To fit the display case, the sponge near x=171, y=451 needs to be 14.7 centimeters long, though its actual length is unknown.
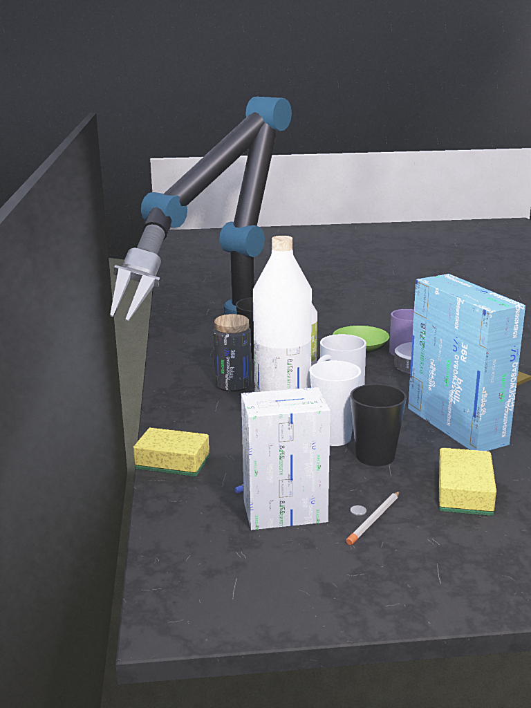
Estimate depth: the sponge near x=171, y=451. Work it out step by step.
True size ≈ 11.2 cm
Edges: (133, 447), (209, 456)
Apparent size = √((209 − 133)² + (456 − 447)²) = 77 px
Focal length ≈ 820 px
Depth = focal length × true size ÷ apparent size = 820 × 11.2 ÷ 77 = 119.3 cm
